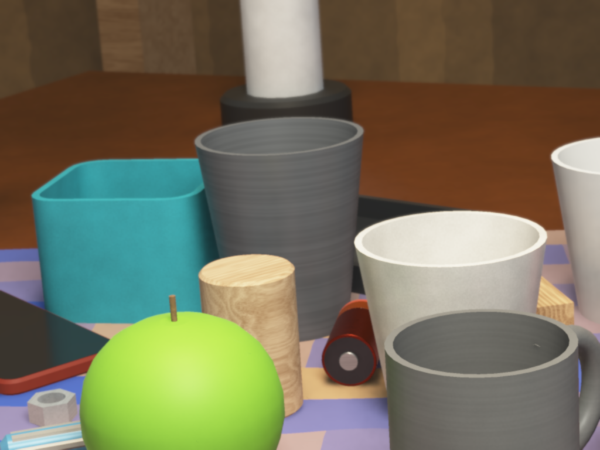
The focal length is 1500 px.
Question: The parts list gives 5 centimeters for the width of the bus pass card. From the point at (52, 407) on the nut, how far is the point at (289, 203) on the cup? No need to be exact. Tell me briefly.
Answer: Just about 15 centimeters.

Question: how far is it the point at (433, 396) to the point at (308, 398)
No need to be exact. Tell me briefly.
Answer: Straight line: 19 centimeters.

